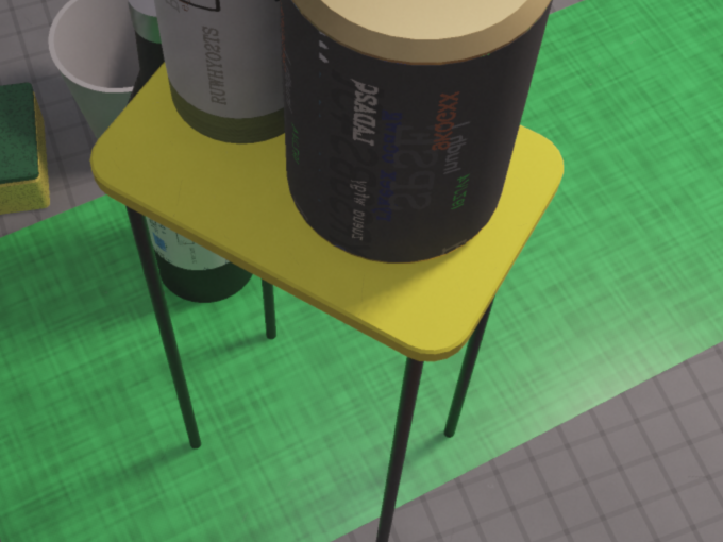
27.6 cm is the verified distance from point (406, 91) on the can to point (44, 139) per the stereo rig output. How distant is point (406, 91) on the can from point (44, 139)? 27.6 cm
